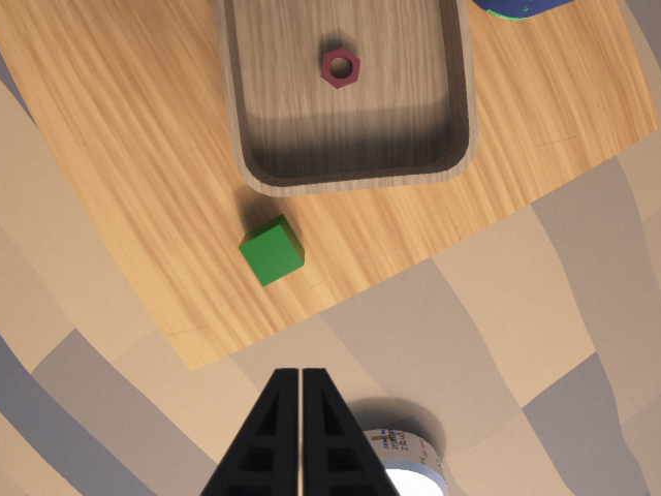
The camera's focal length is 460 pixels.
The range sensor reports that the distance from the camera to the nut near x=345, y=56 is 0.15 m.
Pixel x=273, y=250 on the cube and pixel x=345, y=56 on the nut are 0.07 m apart.
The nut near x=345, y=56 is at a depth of 0.15 m.
